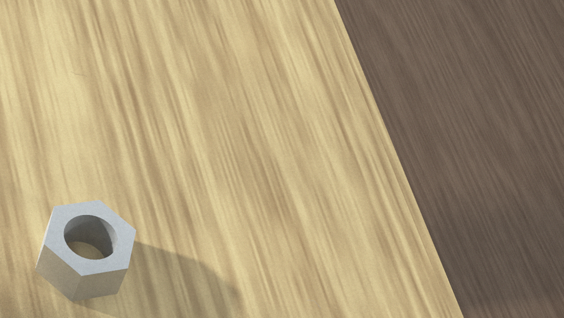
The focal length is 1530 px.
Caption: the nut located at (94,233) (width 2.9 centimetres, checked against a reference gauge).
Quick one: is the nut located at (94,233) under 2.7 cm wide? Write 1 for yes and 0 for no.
0

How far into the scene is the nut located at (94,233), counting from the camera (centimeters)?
It's 51.6 cm away.

